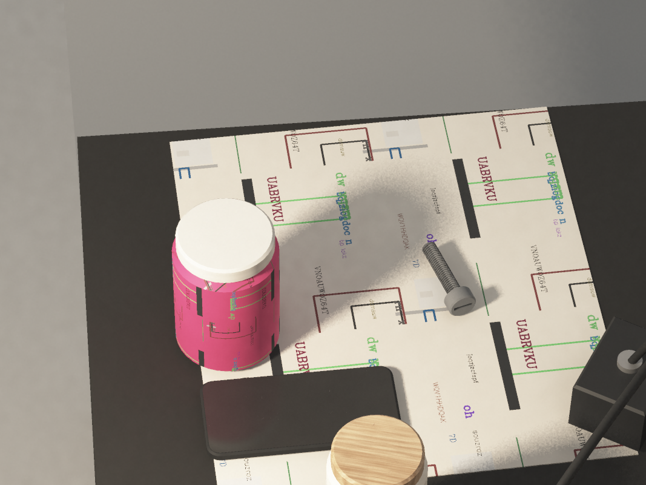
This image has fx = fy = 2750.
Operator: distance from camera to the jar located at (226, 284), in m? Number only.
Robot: 2.04
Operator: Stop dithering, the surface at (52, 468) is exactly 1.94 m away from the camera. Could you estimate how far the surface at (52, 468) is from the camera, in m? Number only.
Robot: 1.94
